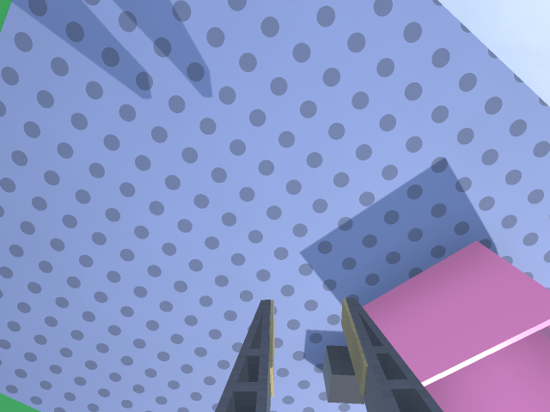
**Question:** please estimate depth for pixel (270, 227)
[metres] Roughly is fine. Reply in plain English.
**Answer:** Roughly 0.21m.

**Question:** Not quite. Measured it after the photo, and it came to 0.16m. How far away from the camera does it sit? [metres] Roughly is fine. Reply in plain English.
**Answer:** The camera is 0.16m from pixel (270, 227).

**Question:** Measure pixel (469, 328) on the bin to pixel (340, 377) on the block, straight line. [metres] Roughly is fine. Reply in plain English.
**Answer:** I get 0.07m.

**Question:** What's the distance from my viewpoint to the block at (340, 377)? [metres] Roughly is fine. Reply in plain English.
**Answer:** Depth: 0.17m.

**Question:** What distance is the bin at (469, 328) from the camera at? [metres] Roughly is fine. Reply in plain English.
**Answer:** 0.13m from the camera.

